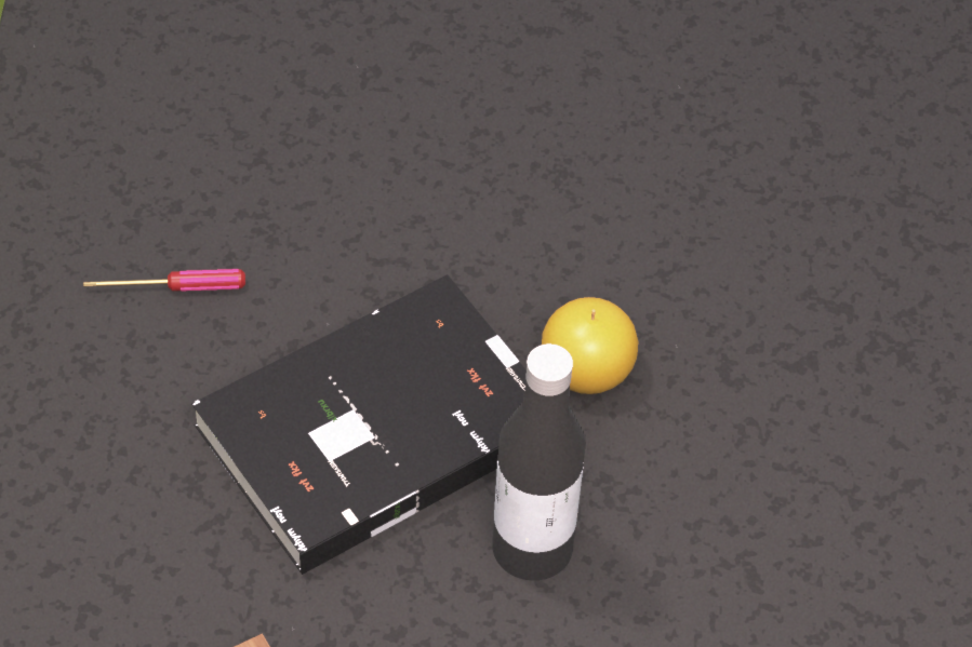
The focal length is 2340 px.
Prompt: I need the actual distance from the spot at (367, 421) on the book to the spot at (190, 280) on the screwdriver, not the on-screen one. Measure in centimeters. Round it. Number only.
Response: 20

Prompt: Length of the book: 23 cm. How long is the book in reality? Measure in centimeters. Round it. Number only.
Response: 23

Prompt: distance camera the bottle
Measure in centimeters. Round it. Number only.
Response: 159

